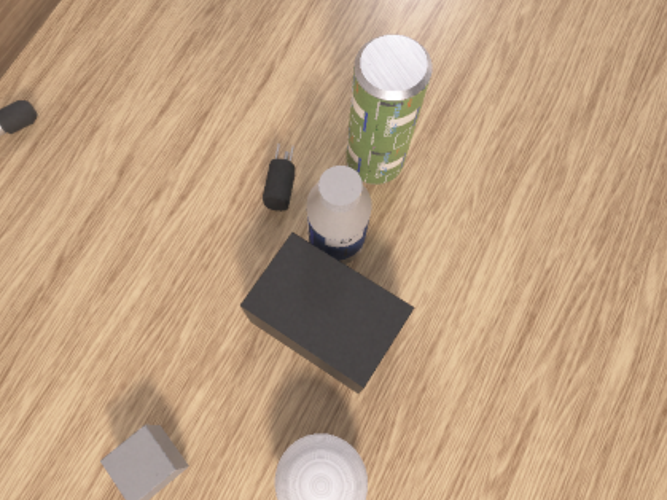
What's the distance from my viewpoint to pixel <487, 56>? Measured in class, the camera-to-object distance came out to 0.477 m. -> It's 0.477 m, as stated.
